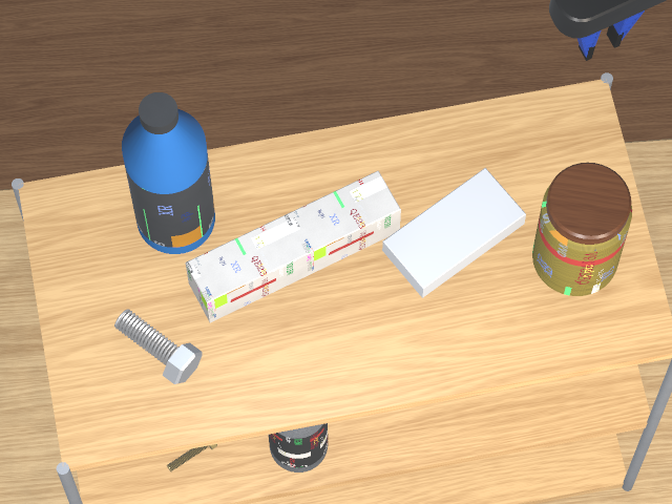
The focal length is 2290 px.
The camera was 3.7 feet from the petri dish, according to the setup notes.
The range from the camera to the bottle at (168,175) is 5.9 feet.
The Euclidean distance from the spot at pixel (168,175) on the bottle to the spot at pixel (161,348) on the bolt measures 0.5 feet.
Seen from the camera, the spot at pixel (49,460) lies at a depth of 7.5 feet.
